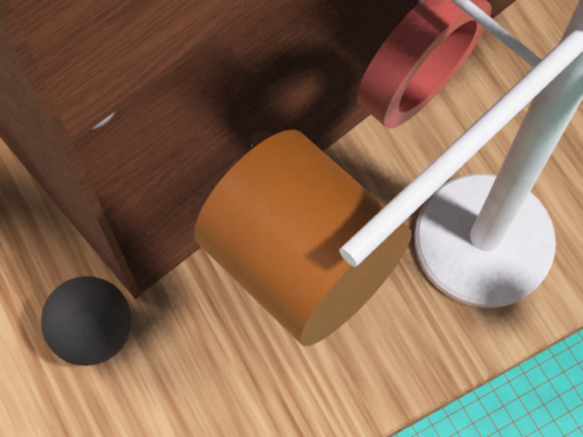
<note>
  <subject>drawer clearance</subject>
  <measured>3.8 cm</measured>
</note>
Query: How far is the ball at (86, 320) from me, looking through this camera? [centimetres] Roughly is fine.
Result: ~75 cm
